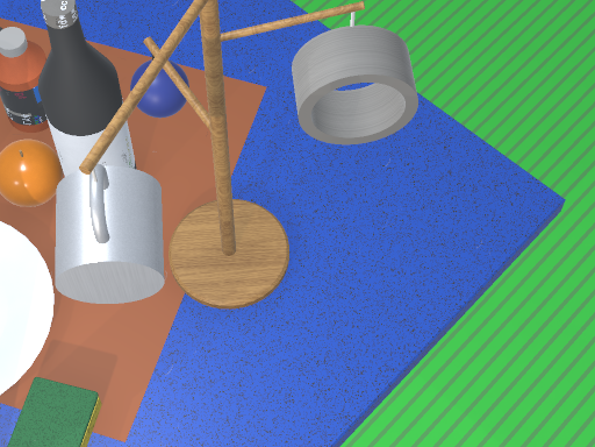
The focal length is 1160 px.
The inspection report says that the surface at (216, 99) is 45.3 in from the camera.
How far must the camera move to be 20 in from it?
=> That comes to 25.3 in.
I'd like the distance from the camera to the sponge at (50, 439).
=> The z-distance from the camera to the sponge at (50, 439) is 51.3 in.
